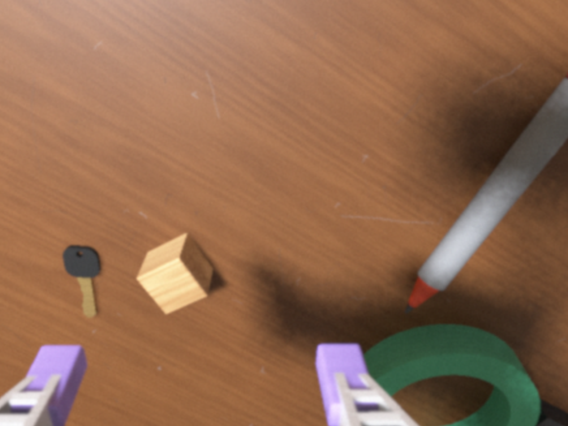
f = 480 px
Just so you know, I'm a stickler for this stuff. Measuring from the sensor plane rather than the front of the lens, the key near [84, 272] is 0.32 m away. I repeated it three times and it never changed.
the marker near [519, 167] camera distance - 0.28 m.
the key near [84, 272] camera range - 0.32 m.
